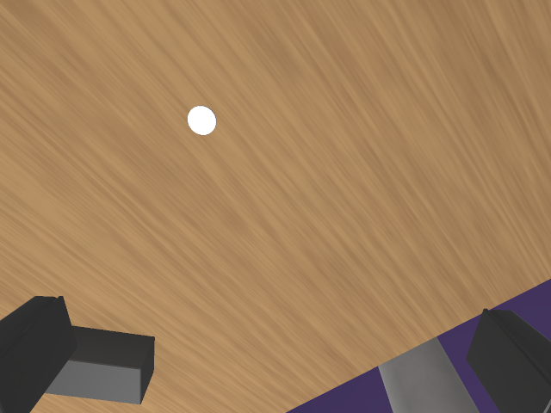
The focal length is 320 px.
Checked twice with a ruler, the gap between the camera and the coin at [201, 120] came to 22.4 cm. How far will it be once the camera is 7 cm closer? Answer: 15.4 cm.
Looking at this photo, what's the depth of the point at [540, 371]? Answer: 6.9 cm.
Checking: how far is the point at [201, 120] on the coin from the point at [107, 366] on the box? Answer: 23.6 cm.
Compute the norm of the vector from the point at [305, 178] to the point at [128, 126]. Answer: 13.5 cm.
